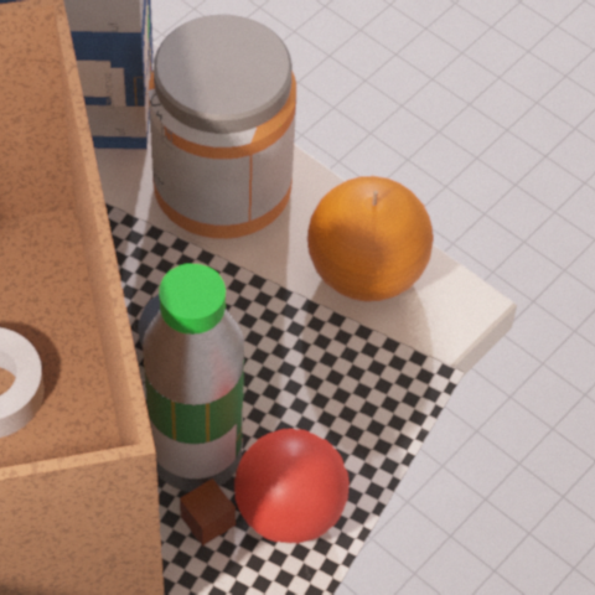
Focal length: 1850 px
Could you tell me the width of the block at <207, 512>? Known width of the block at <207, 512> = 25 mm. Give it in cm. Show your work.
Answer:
Actual size: about 2.5 cm, as given
So the width is 2.5 cm.
